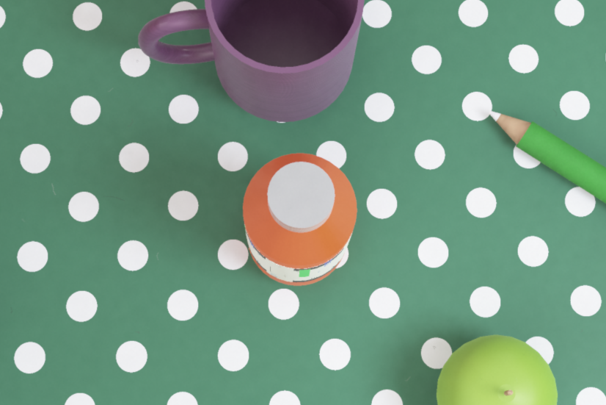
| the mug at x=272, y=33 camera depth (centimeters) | 68 |
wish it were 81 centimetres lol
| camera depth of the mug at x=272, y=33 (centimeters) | 68 |
